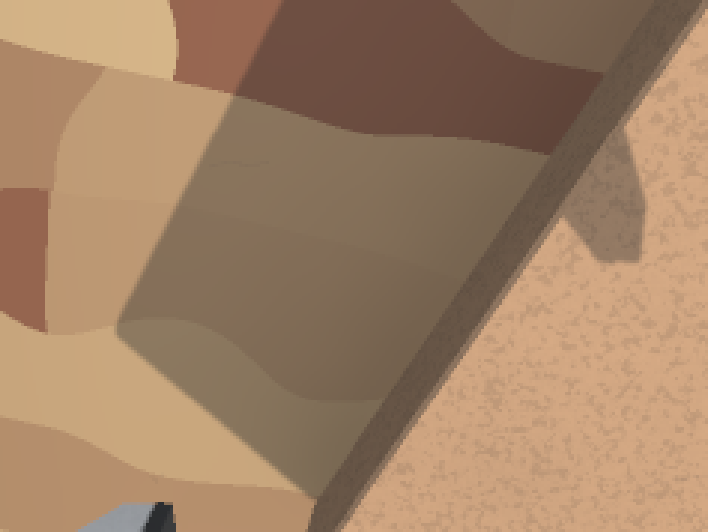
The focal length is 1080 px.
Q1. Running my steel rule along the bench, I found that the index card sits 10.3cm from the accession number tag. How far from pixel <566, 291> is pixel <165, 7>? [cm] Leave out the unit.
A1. 7.2

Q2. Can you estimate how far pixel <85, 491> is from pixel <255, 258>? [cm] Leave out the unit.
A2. 6.1

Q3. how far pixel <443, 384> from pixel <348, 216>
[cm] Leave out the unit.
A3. 3.4

